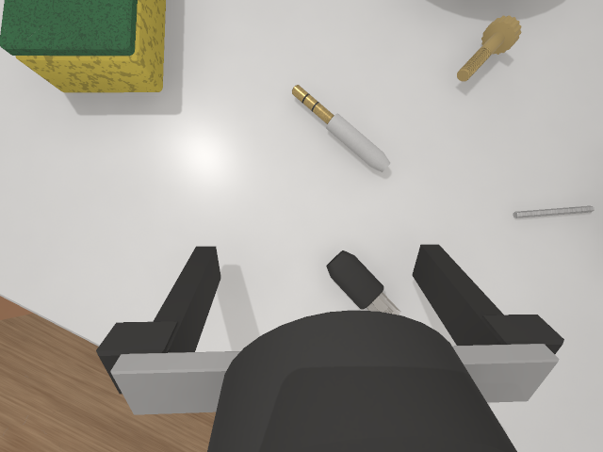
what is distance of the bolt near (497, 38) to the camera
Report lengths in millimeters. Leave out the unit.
156
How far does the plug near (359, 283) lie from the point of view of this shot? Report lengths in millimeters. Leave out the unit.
137
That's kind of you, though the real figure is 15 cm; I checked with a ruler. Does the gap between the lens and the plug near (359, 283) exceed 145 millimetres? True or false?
True
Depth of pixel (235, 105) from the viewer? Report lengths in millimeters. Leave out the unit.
174
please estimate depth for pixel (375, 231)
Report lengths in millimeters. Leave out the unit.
167
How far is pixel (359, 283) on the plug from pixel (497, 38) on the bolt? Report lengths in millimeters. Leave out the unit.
184
